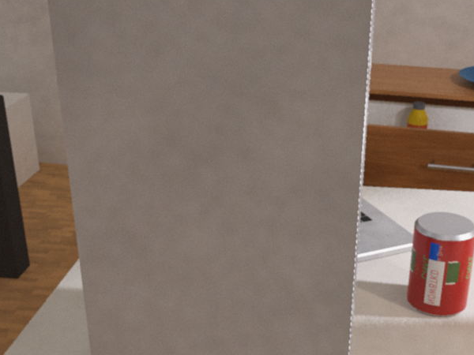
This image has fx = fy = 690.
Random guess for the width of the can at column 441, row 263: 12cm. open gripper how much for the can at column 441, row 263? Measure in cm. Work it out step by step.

Depth ≈ 81.5 cm
Edge pixels: (410, 260), (471, 268)
Apparent span = √((471 − 410)² + (268 − 260)²) = 62 px
Physical span = depth × apparent span / focal length = 81.5 × 62 / 690 = 7.3 cm
